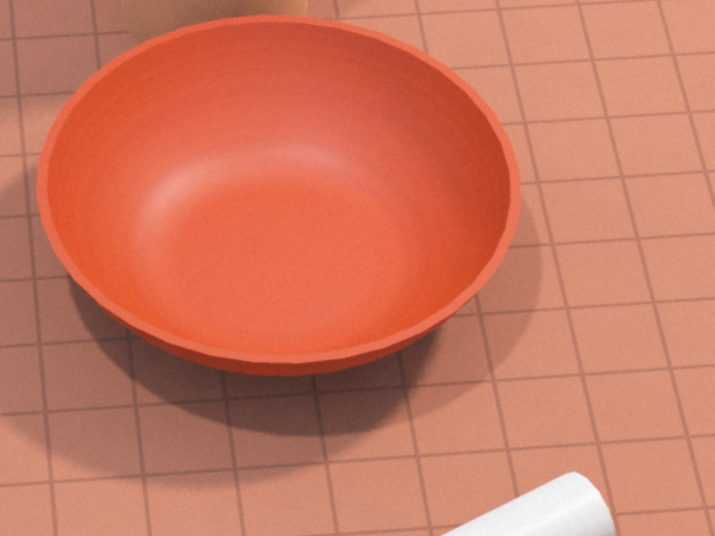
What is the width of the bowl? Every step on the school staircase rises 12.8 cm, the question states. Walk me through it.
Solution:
Depth ≈ 97.8 cm
Edges: (37, 195), (519, 195)
Size in pixels = 519 − 37 = 482 px
Focal length ≈ 3350 px
True size = depth × size in pixels ÷ focal length = 97.8 × 482 ÷ 3350 = 14.1 cm
